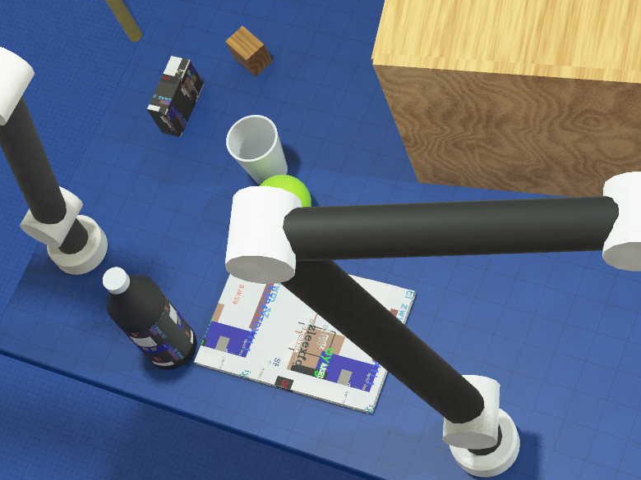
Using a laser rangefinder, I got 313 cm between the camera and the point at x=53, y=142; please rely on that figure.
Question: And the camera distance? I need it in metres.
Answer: 3.13 m

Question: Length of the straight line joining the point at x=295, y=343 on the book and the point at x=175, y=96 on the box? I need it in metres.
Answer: 0.4 m

